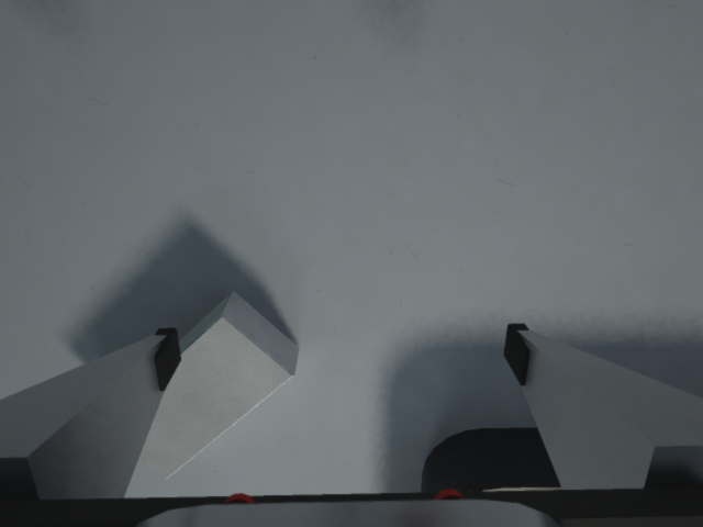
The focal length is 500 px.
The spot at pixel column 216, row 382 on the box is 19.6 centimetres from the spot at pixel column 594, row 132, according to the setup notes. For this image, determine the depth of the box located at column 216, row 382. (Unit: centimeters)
About 22.5 centimetres.

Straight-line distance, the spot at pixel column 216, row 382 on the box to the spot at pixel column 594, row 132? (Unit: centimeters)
19.6 centimetres.

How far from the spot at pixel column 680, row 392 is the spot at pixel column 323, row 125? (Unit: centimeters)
About 15.2 centimetres.

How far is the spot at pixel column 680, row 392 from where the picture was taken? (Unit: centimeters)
About 11.4 centimetres.

